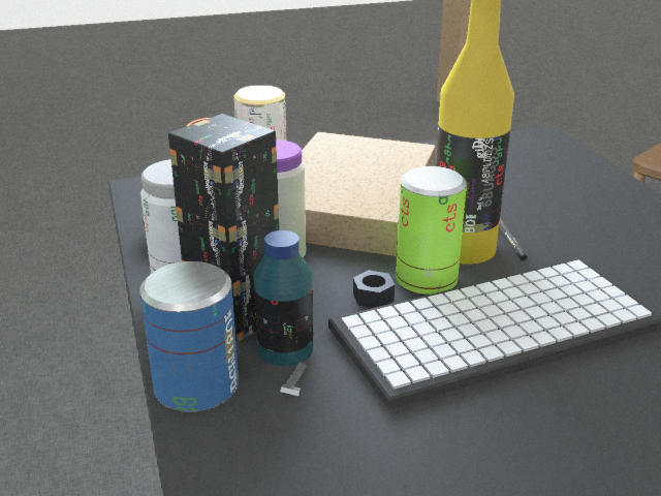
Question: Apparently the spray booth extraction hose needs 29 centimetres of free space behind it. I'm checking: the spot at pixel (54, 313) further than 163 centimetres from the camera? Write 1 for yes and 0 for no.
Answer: 1

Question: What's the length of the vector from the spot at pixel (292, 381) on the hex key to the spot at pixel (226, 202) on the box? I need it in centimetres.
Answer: ~17 centimetres

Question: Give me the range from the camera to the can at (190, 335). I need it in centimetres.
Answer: ~63 centimetres

